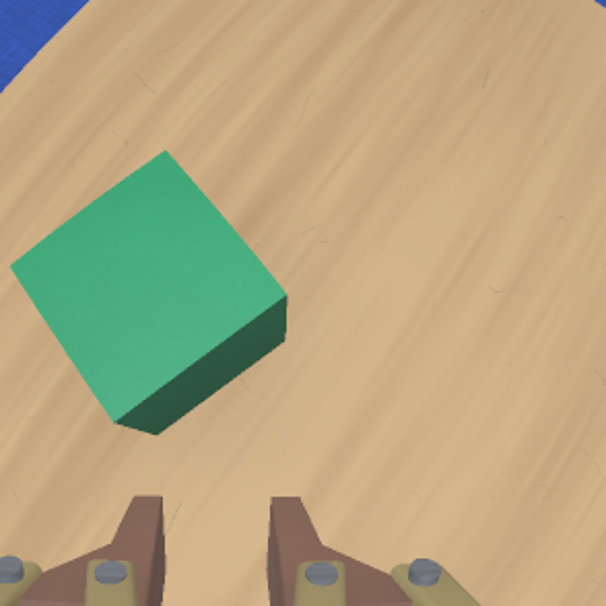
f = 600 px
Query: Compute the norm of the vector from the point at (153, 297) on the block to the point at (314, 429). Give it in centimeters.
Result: I get 6.1 cm.
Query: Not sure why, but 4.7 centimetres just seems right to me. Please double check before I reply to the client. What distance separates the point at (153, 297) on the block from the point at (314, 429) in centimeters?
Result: I get 6.1 cm.
